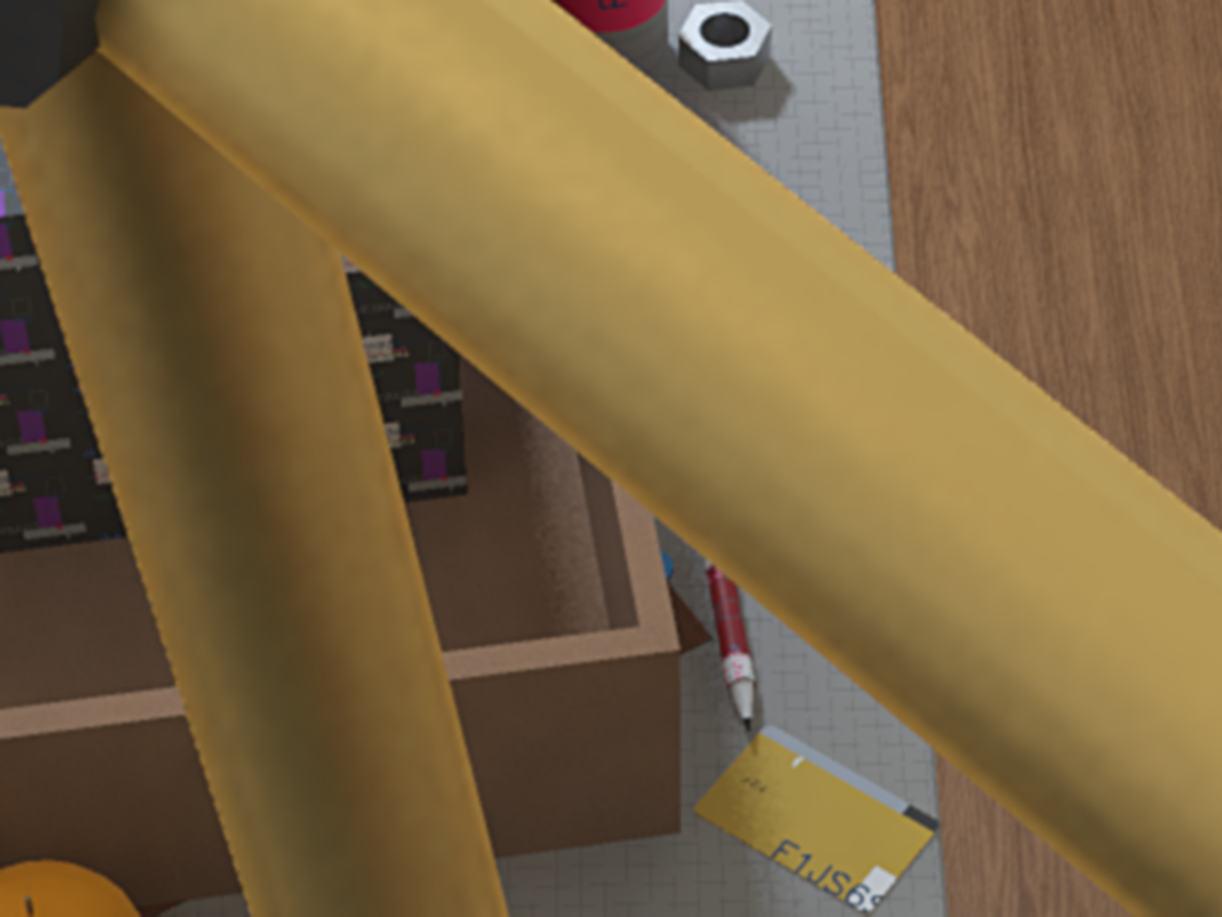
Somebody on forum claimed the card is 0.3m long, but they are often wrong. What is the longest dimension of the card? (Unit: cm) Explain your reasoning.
Depth ≈ 159.4 cm
Edge pixels: (730, 766), (904, 868)
Span in pixels = √((904 − 730)² + (868 − 766)²) = 202 px
Focal length ≈ 3960 px
Actual span = depth × span in pixels ÷ focal length = 159.4 × 202 ÷ 3960 = 8.1 cm
